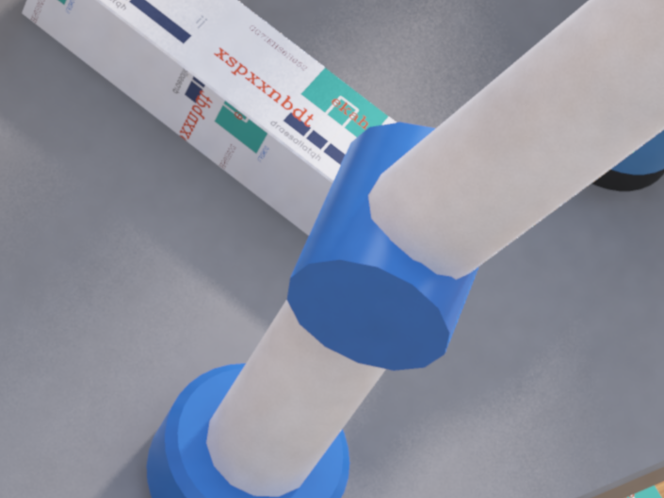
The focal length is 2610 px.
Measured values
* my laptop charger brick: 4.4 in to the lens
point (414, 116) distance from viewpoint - 45.2 in
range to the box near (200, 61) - 42.3 in
